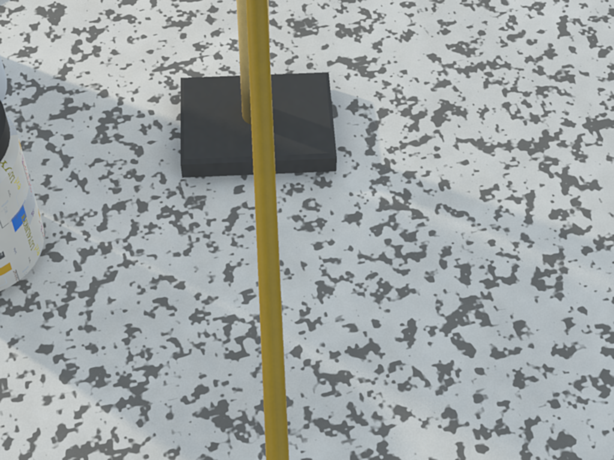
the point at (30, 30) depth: 28.5 inches
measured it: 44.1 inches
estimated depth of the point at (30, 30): 44.1 inches
